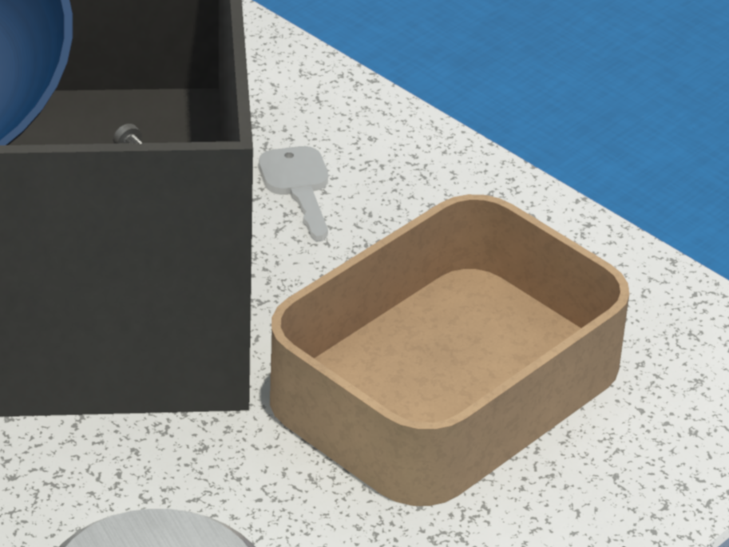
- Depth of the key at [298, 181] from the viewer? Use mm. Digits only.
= 1057
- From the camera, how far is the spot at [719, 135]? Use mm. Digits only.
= 2438
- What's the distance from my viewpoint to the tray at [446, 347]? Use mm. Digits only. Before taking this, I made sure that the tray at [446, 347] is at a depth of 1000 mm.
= 1000
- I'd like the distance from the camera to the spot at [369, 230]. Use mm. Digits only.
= 1058
